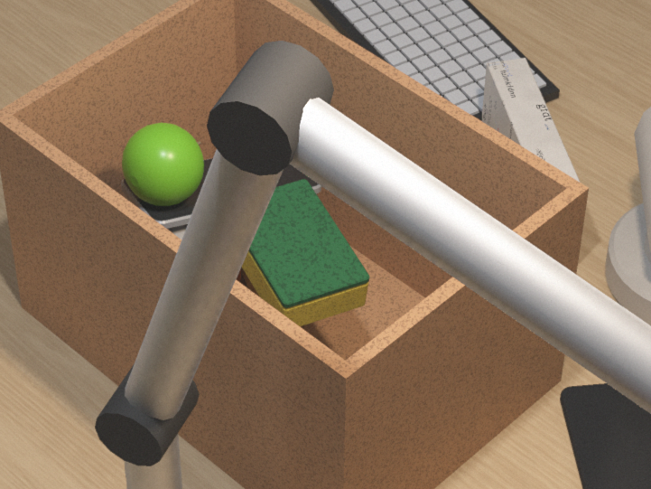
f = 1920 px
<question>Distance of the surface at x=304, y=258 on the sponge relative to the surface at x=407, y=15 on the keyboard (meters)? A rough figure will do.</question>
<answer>0.5 m or so.</answer>
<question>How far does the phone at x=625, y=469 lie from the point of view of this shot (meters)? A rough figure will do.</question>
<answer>Roughly 1.5 m from the viewpoint.</answer>
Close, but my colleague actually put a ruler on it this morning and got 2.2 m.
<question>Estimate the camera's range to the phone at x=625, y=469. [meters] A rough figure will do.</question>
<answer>The depth is 2.2 m.</answer>
